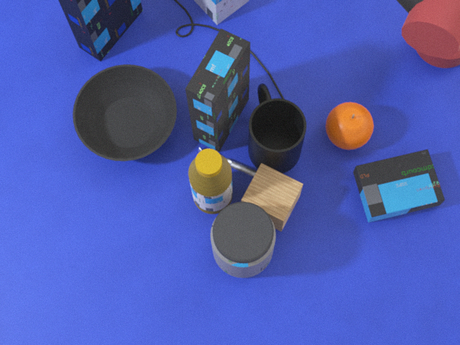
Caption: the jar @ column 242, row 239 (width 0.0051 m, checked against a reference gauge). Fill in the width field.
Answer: Roughly 0.072 m. The 0.0051 m figure must have the wrong number or unit.
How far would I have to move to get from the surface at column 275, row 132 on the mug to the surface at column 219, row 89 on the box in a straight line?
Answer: My estimate is 0.177 m.
